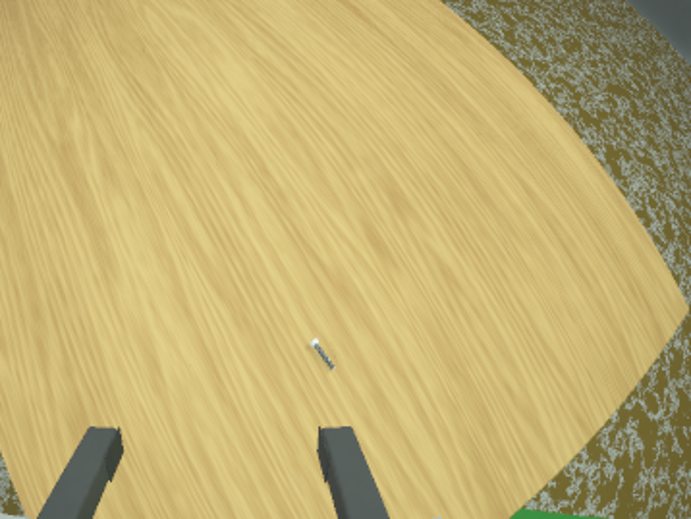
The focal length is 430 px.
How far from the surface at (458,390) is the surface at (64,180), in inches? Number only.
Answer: 13.9
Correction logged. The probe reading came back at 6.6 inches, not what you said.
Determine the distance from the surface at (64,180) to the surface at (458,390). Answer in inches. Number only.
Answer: 6.6
